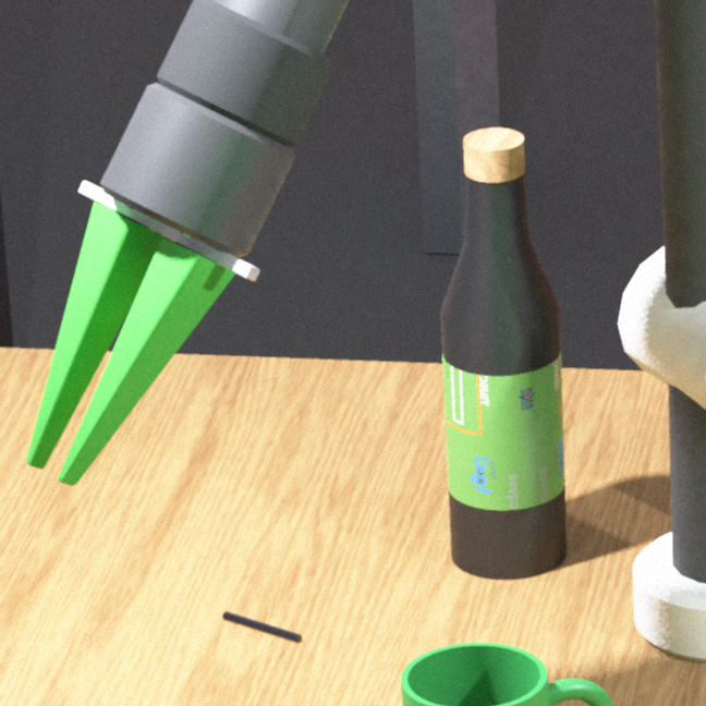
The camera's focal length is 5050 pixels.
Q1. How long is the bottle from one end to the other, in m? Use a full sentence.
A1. The true length of the bottle, not its pixel size, is 0.24 metres.

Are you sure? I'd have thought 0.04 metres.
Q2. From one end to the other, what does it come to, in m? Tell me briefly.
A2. Along its longest axis, the bottle measures 0.24 metres.

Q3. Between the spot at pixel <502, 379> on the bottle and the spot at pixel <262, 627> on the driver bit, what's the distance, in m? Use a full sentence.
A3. The distance from the spot at pixel <502, 379> on the bottle to the spot at pixel <262, 627> on the driver bit is 0.17 metres.

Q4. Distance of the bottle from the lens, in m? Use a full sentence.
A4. Seen from the camera, the bottle lies at a depth of 2.54 metres.

